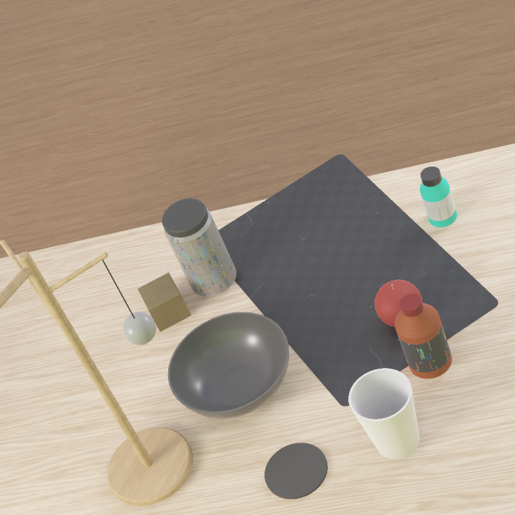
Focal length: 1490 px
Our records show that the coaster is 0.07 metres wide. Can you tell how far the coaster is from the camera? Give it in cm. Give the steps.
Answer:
Physical span = 7.0 cm (given)
Edges: (267, 485), (325, 456)
Span in pixels = sqrt((325 - 267)**2 + (485 - 456)**2) = 65 px
Distance = focal length * physical span / span in pixels = 1490 * 7.0 / 65 = 160.5 cm
